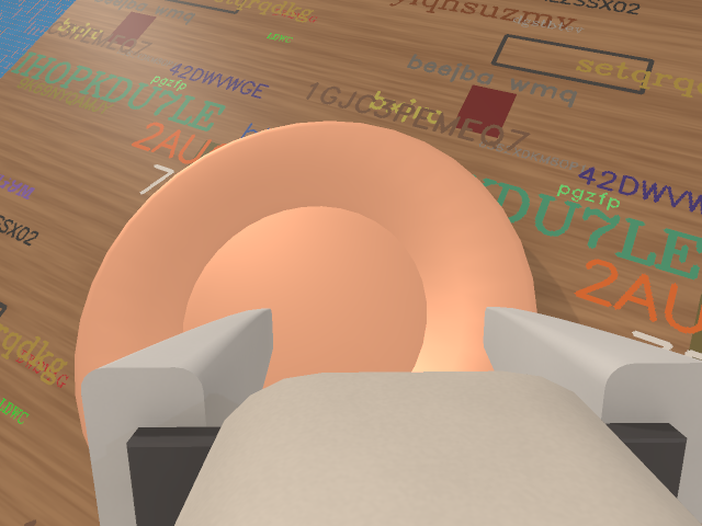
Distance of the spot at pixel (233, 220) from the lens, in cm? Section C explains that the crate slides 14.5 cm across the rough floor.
Roughly 25.1 cm
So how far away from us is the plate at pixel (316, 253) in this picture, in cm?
Roughly 23.7 cm
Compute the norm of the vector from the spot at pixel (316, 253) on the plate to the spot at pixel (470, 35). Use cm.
Roughly 17.2 cm
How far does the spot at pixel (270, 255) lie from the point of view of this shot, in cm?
Roughly 24.1 cm
